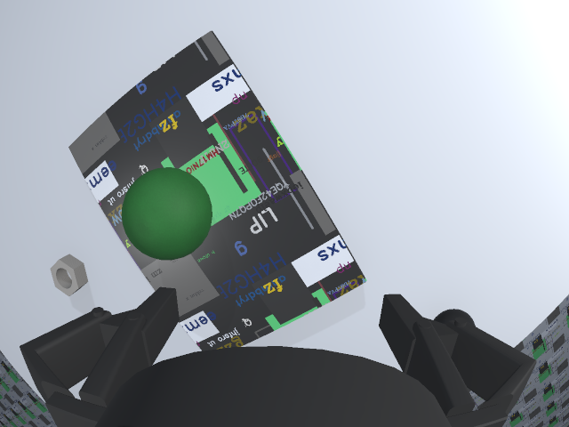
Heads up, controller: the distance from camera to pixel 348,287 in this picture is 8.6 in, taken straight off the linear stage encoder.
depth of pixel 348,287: 8.6 in
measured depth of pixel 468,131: 8.3 in
